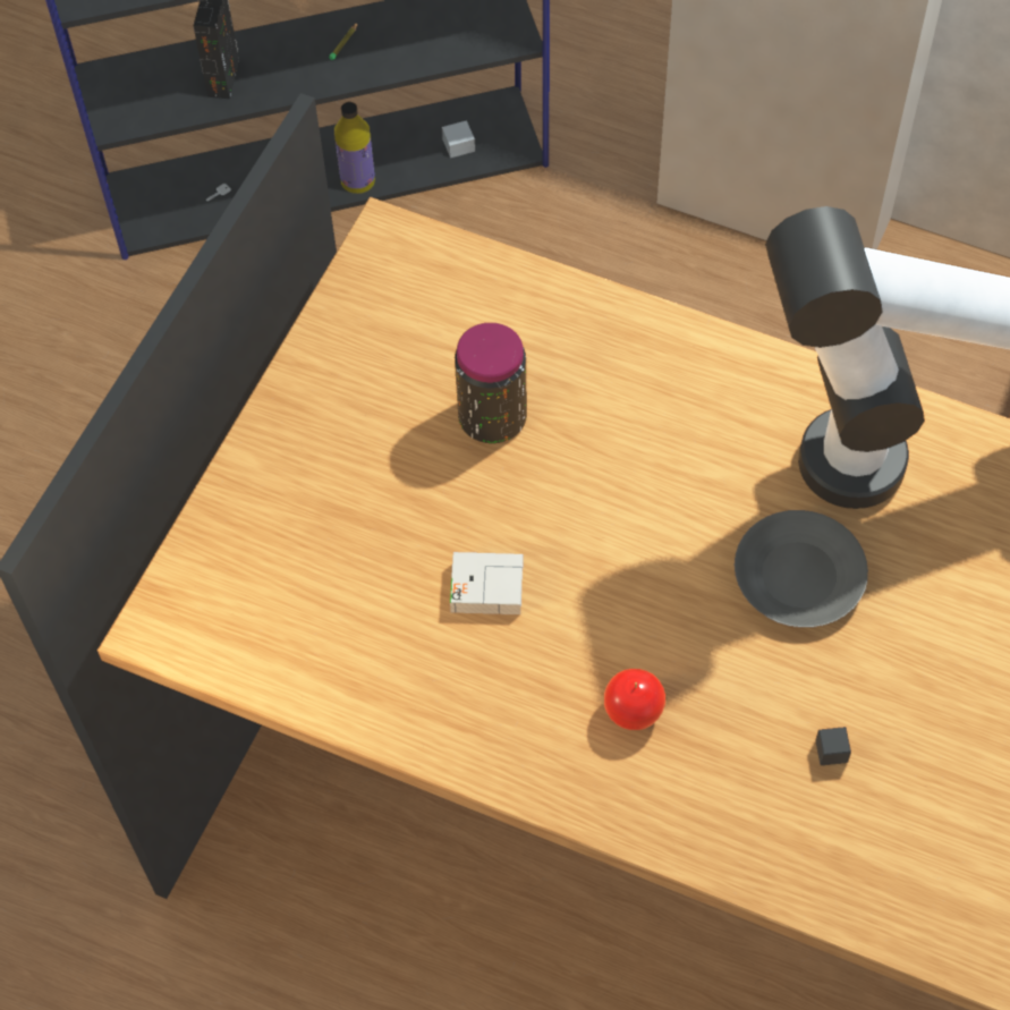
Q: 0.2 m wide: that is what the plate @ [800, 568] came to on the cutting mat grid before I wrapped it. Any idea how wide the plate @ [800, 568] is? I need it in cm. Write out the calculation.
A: Actual size: about 20.0 cm (as stated)
No estimate is needed, so the answer is 20.0 cm.
